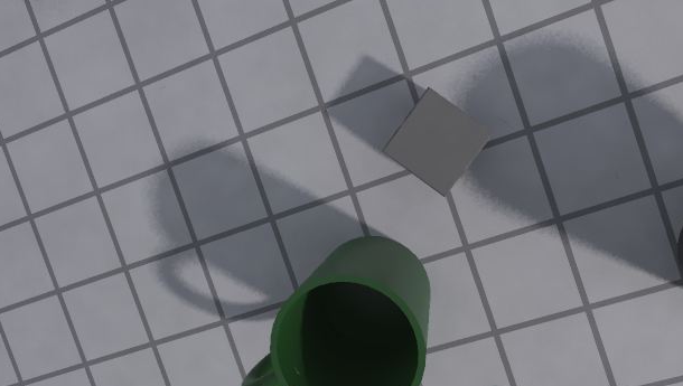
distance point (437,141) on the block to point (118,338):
237 mm
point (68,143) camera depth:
370 mm
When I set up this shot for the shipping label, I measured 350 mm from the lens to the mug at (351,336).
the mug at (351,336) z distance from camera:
350 mm
